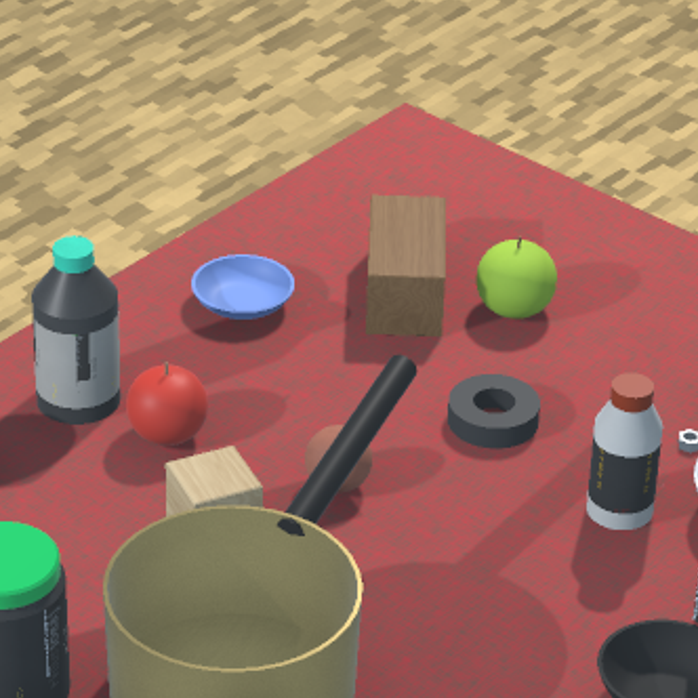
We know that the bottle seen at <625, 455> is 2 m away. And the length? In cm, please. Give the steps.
Depth = 200.0 cm (as stated)
Opposite edges: (618, 529), (634, 372)
Apparent span = √((634 − 618)² + (529 − 372)²) = 158 px
Focal length ≈ 3020 px
Physical span = depth × apparent span / focal length = 200.0 × 158 / 3020 = 10.5 cm
